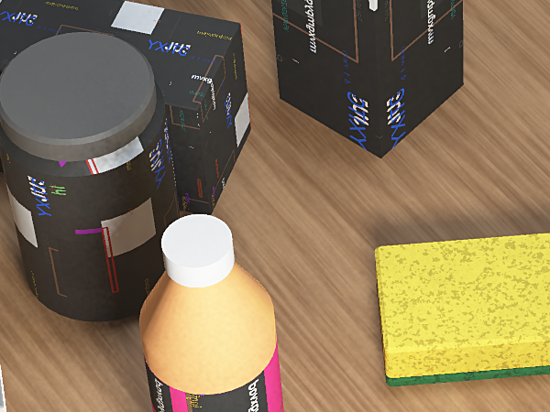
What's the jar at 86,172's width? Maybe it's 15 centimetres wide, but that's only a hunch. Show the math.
Depth ≈ 115.1 cm
Edge pixels: (8, 194), (171, 159)
Apparent size = √((171 − 8)² + (194 − 159)²) = 167 px
Focal length ≈ 2400 px
Real size = depth × apparent size ÷ focal length = 115.1 × 167 ÷ 2400 = 8.0 cm
